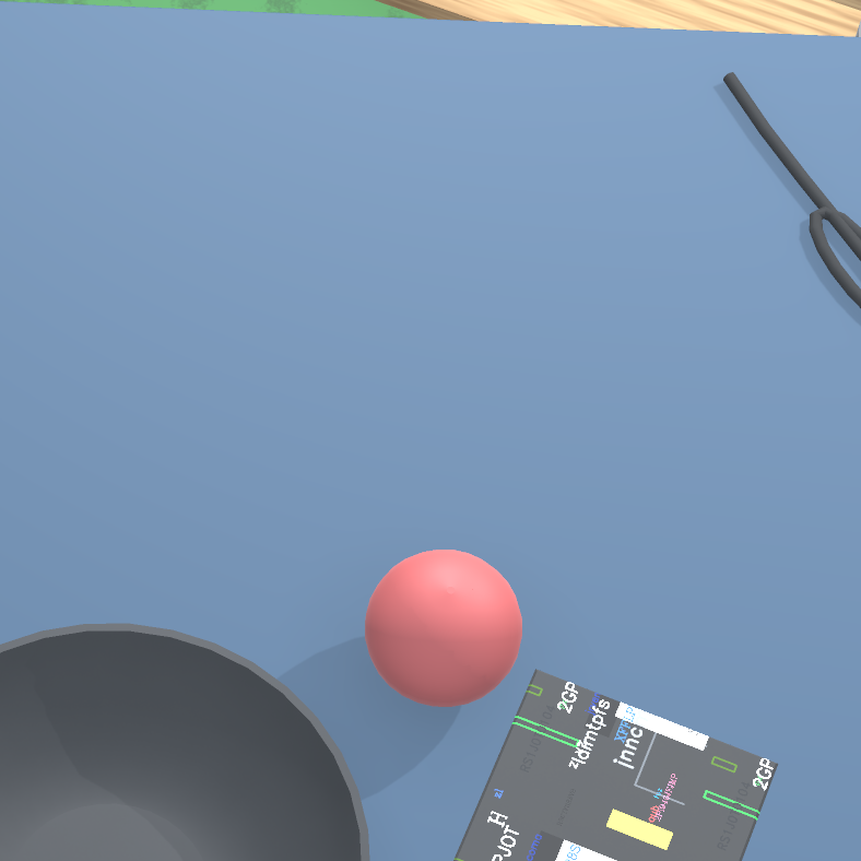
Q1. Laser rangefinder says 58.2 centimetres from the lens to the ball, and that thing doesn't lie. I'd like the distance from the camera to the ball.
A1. 58.2 centimetres

